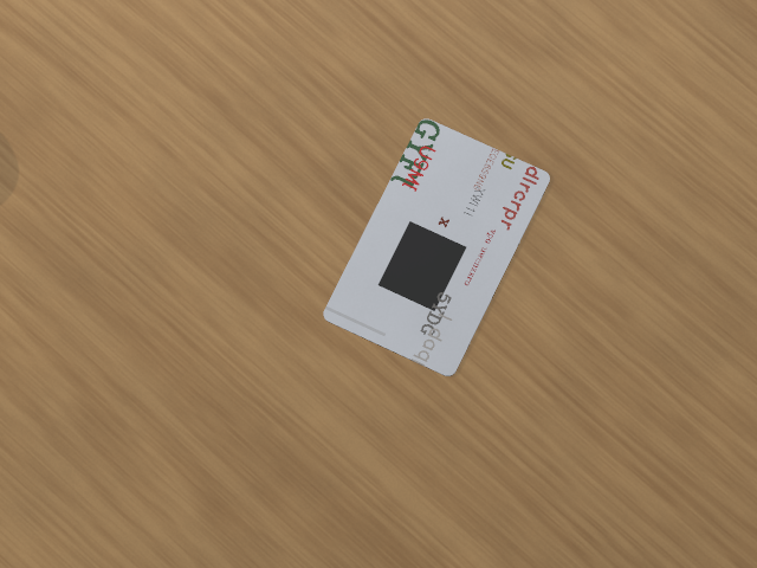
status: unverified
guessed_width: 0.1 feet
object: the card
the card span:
0.3 feet
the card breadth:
0.2 feet
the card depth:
4 feet
